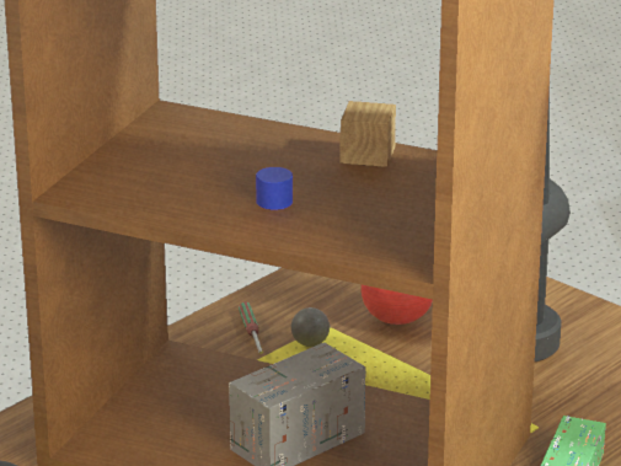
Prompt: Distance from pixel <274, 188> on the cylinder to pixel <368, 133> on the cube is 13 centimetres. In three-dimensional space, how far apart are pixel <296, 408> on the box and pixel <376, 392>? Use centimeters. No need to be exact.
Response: about 17 centimetres

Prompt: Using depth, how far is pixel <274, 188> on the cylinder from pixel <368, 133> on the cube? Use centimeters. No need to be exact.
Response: 13 centimetres

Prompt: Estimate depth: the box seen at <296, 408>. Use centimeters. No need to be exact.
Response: about 212 centimetres

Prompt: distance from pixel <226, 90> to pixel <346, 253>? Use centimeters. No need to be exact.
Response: about 296 centimetres

